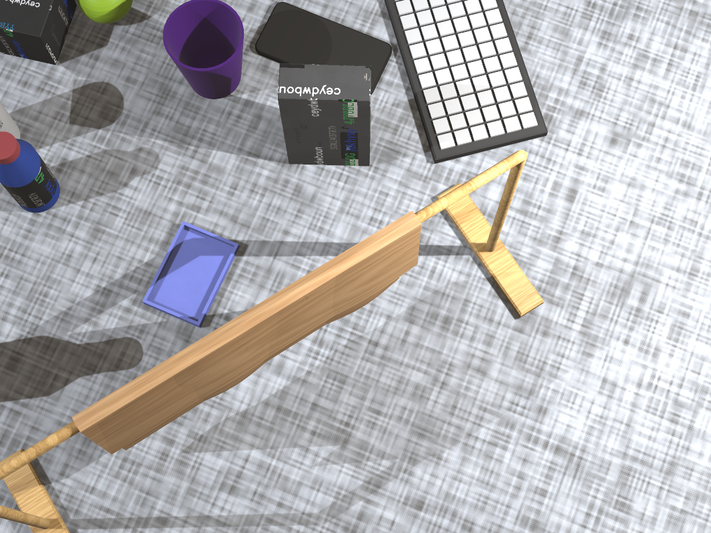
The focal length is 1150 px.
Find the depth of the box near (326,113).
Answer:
about 1.143 m
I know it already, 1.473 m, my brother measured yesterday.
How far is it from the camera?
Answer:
1.473 m
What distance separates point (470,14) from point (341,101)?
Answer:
about 0.356 m
